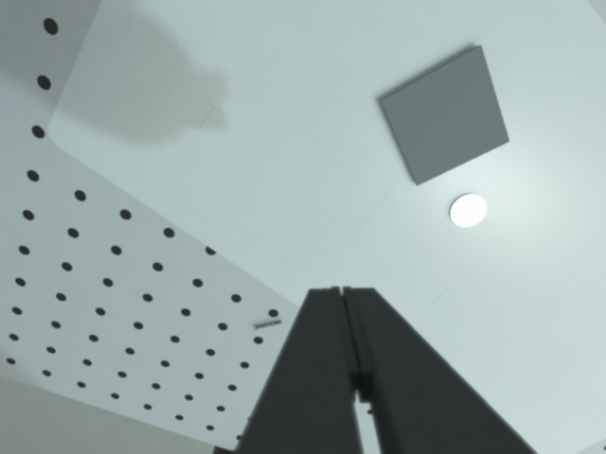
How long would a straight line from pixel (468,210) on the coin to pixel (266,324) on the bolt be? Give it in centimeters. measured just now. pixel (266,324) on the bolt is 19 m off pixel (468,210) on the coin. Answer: I think there's been a mix-up: it looks like 19 cm, not 19 m.
